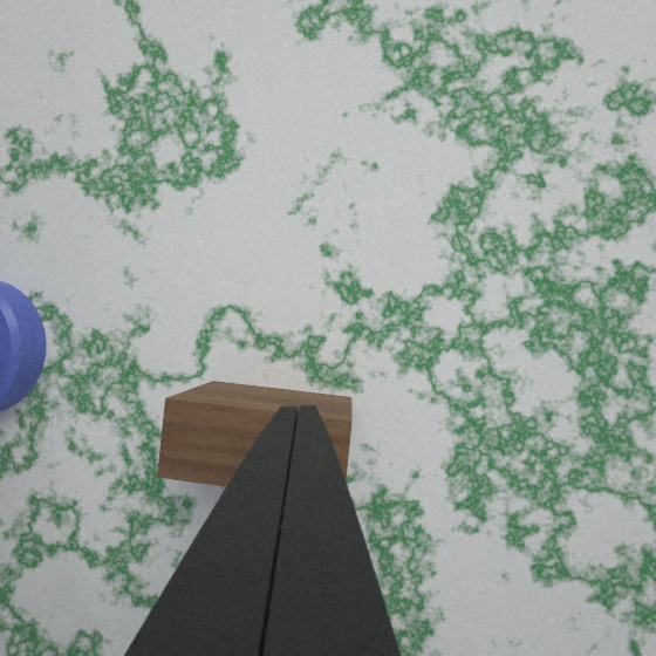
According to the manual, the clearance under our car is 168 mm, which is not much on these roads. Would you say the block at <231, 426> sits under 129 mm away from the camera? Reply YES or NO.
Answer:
NO.
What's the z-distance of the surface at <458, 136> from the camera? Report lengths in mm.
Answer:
202
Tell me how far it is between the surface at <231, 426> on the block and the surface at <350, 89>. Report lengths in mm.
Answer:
207
